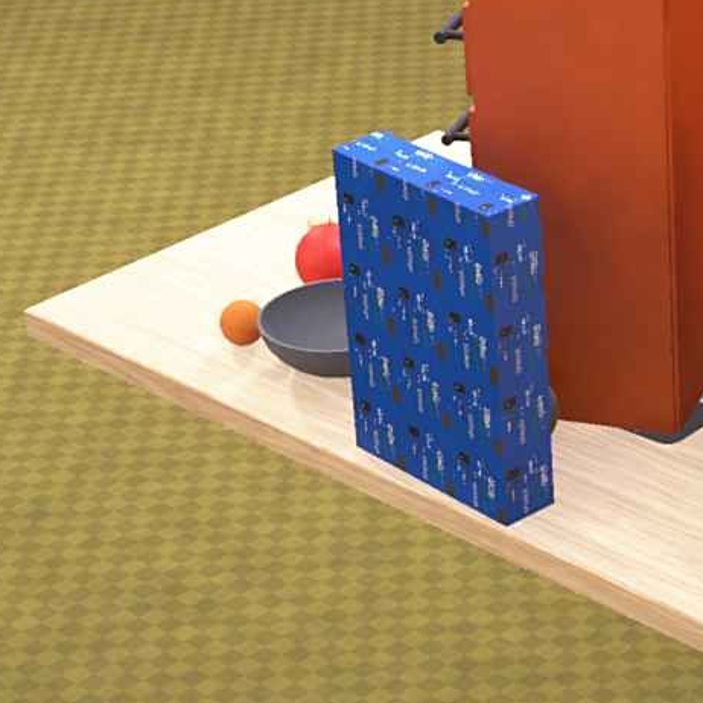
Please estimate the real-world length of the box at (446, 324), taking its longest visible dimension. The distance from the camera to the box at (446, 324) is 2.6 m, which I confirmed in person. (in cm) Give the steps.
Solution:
Distance = 260.0 cm (your figure)
Edge pixels: (434, 153), (462, 503)
Apparent size = sqrt((462 - 434)^2 + (503 - 153)^2) = 351 px
Focal length: about 2890 px
Physical size = distance * apparent size / focal length = 260.0 * 351 / 2890 = 31.6 cm
